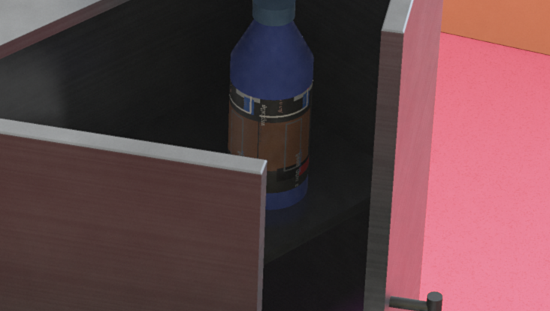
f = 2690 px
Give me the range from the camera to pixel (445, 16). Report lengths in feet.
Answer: Roughly 12.4ft.
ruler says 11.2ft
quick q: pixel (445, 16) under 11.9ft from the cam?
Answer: yes
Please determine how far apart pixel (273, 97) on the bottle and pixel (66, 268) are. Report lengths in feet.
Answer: Straight line: 1ft.
